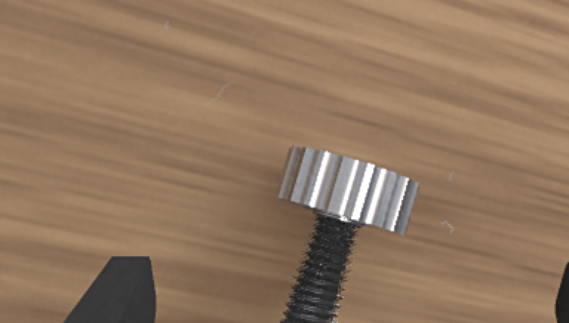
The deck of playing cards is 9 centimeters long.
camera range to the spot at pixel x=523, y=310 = 19.1 centimeters
